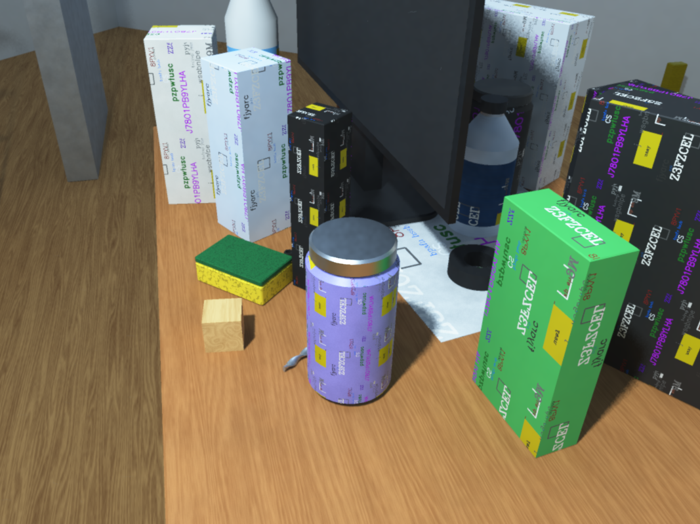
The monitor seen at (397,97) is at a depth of 64.5 cm.
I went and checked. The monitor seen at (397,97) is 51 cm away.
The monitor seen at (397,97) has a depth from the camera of 51 cm.
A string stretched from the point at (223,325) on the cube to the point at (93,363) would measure 87 cm.
